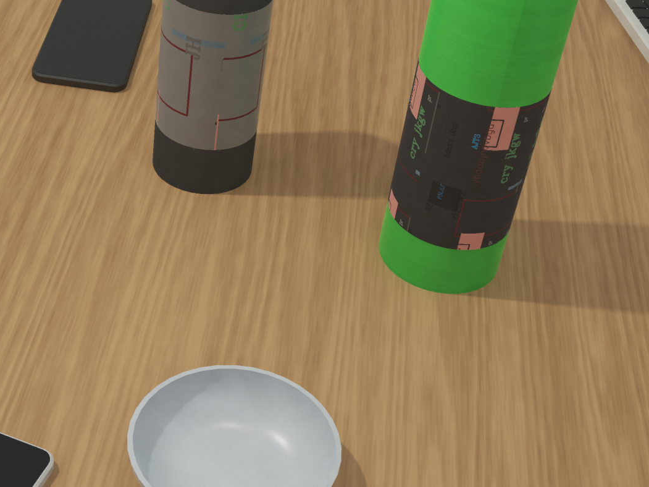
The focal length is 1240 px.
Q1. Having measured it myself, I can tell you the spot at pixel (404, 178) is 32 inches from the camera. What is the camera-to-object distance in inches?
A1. 32 inches.

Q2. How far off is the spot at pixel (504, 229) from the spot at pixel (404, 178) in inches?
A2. 3 inches.

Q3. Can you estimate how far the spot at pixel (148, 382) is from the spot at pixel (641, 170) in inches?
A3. 18.2 inches.

